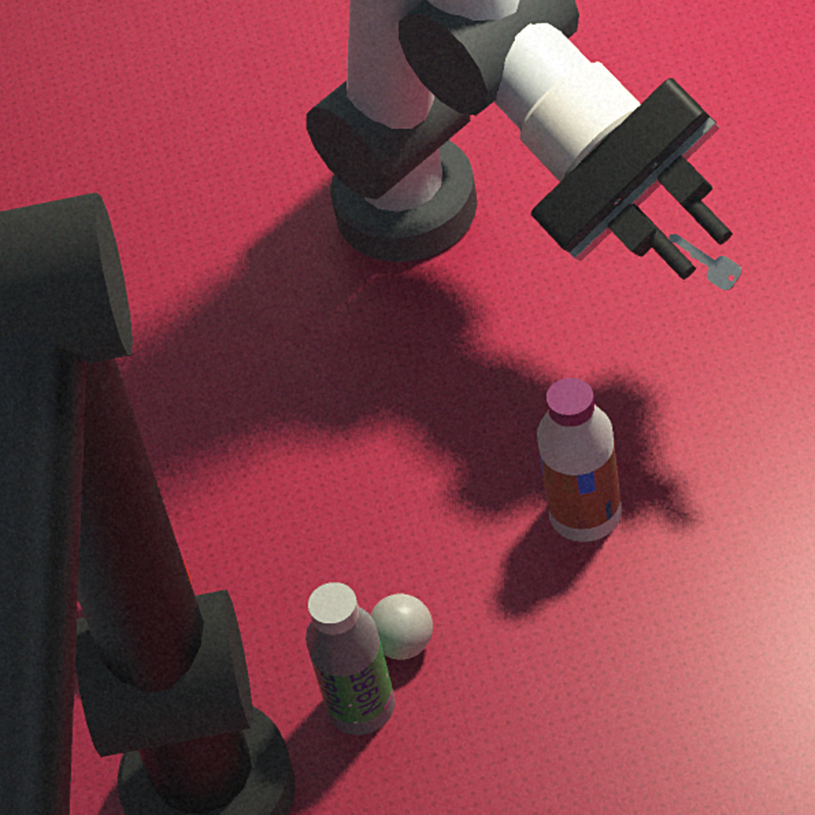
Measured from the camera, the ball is 166 cm away.
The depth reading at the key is 165 cm.
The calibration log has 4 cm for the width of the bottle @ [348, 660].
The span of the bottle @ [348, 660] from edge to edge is 4 cm.
